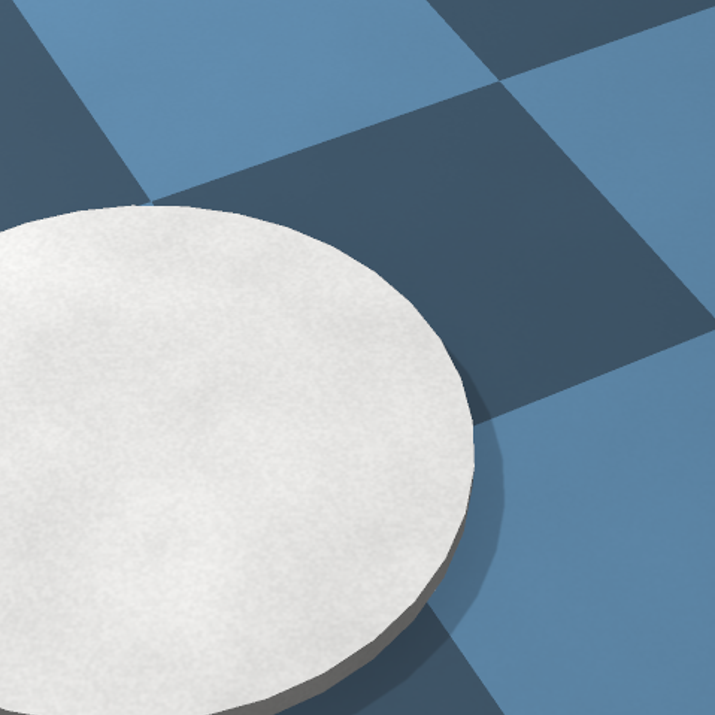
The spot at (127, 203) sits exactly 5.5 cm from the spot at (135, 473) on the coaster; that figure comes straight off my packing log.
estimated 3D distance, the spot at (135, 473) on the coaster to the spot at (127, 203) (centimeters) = 5.5
